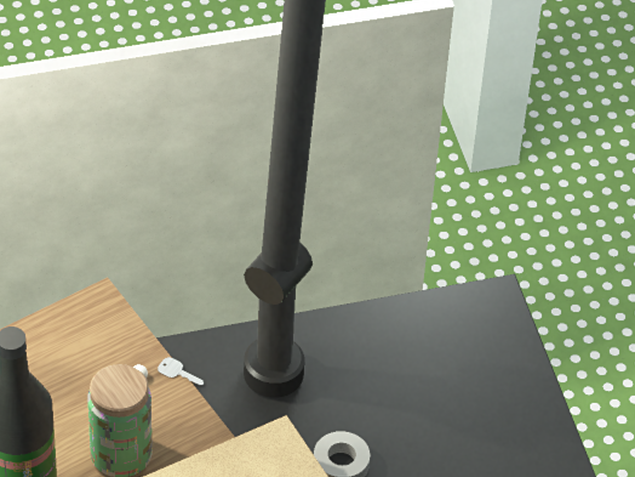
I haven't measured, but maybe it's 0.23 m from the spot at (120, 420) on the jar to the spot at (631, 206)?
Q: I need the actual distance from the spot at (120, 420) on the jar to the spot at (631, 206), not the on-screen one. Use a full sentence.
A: From the spot at (120, 420) on the jar to the spot at (631, 206) it is 1.61 m.
